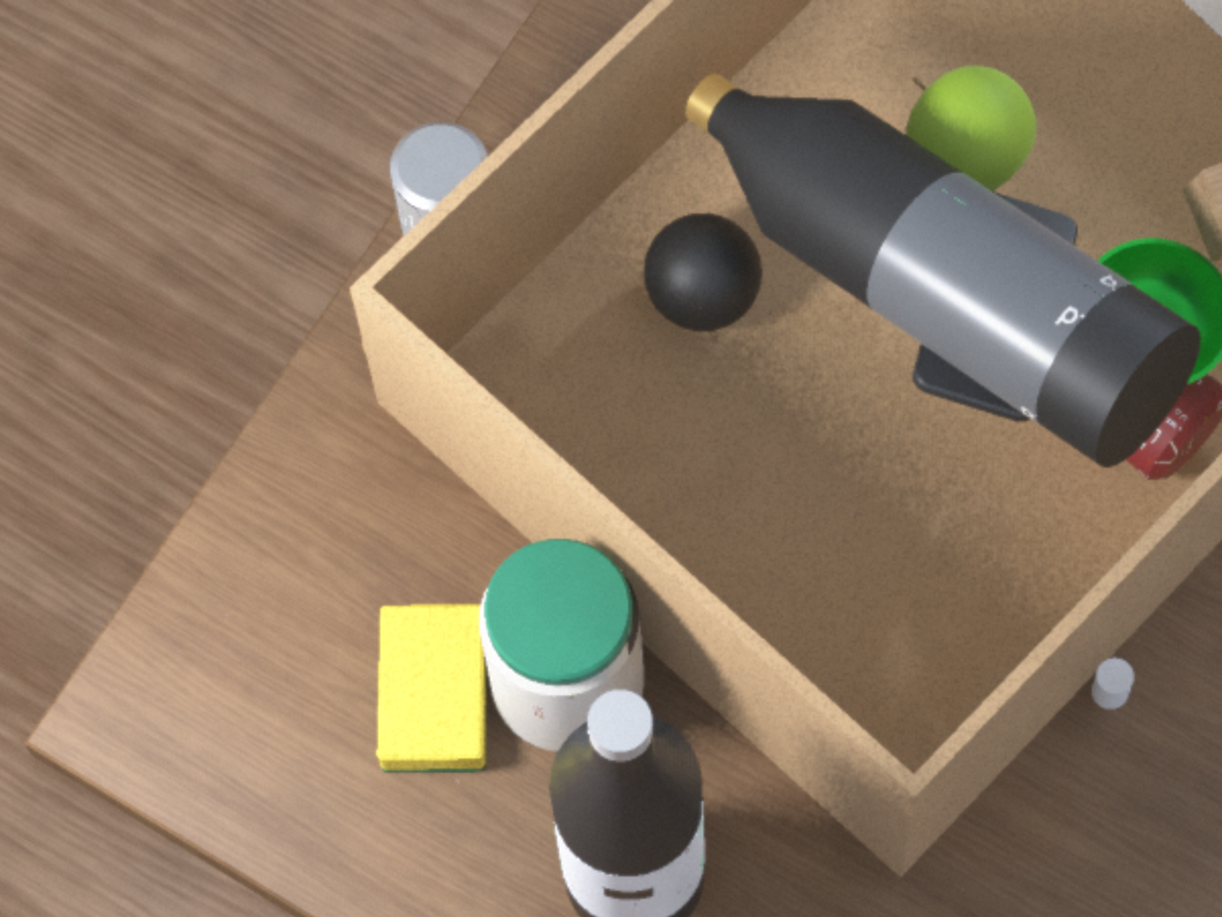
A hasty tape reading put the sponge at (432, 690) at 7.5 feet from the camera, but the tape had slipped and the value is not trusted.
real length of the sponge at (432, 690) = 0.3 feet
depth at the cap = 6.8 feet
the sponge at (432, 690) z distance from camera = 6.8 feet
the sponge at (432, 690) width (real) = 0.2 feet
